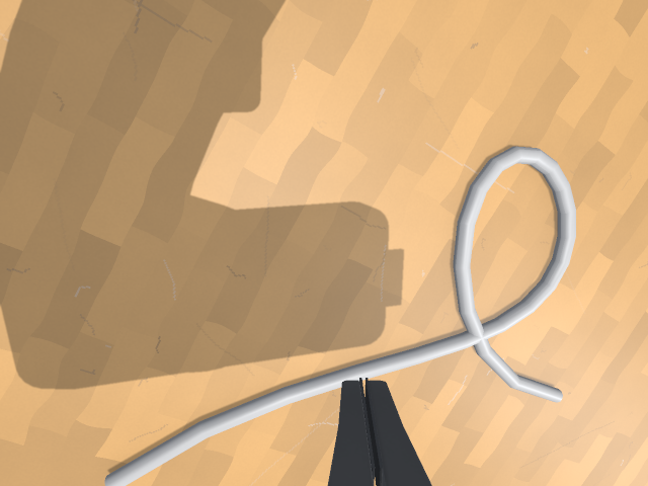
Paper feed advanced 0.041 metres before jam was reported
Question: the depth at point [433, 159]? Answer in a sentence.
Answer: The depth of point [433, 159] is 0.137 metres.

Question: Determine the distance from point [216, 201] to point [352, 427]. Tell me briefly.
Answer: Straight-line distance, point [216, 201] to point [352, 427]: 0.078 metres.

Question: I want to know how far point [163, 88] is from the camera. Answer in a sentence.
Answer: The camera sees point [163, 88] at a depth of 0.111 metres.

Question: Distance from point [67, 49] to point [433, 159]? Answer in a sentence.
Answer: Measured point to point, point [433, 159] and point [67, 49] are 0.116 metres apart.

